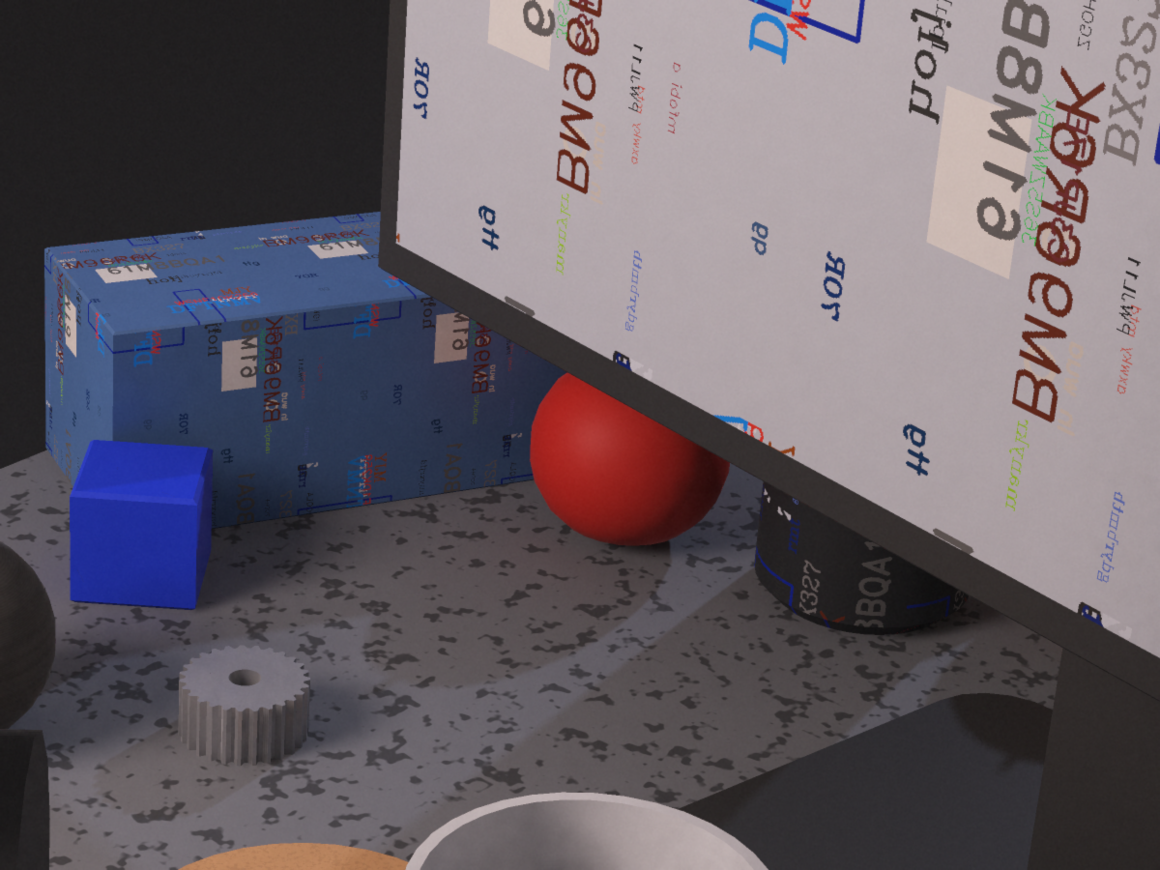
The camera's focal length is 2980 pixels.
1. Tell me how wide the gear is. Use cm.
3.6
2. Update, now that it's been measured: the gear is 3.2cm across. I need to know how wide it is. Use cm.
3.2
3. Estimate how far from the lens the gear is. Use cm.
73.1
